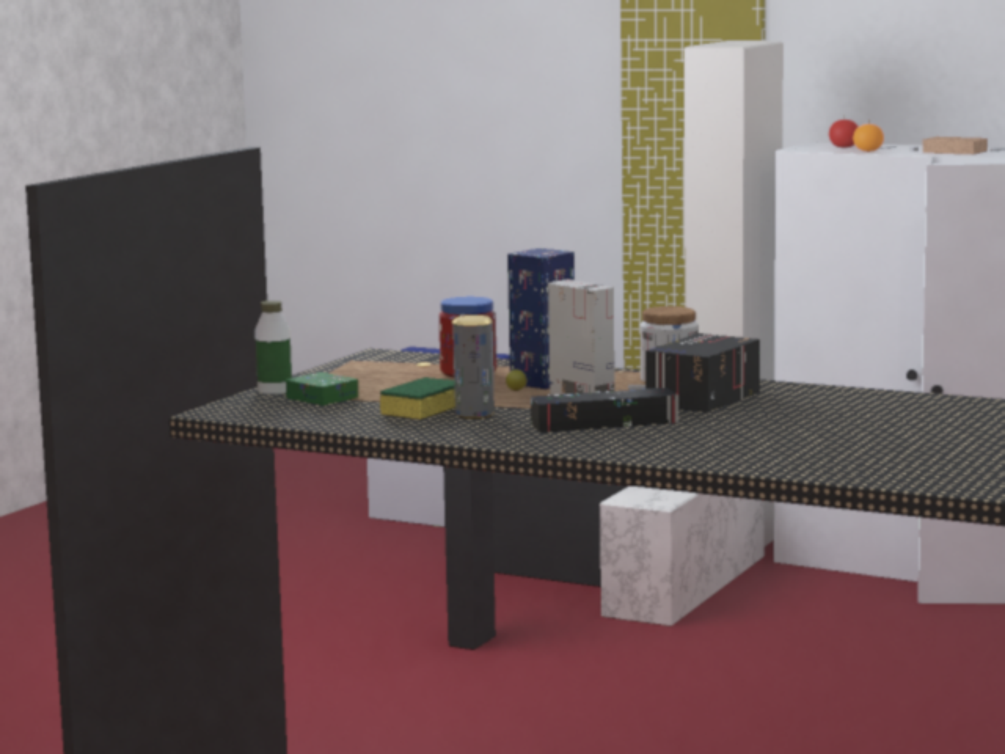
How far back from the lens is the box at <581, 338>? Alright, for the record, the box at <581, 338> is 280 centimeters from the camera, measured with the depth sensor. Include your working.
Depth = 280.0 cm (from the question)
There's nothing to calculate: the depth is 280.0 cm.
